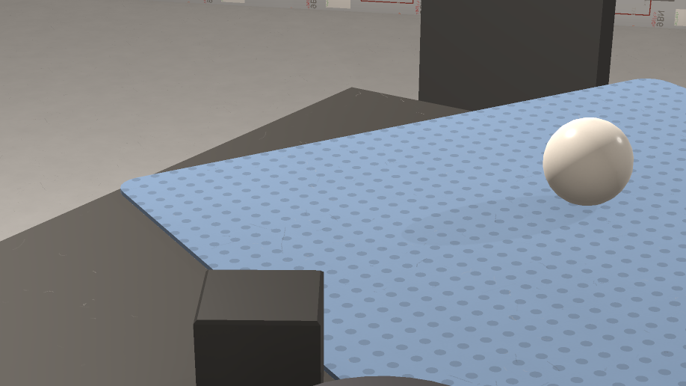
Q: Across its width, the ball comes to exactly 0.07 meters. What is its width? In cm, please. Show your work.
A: True span: about 7.0 cm (from the question)
So the width is 7.0 cm.
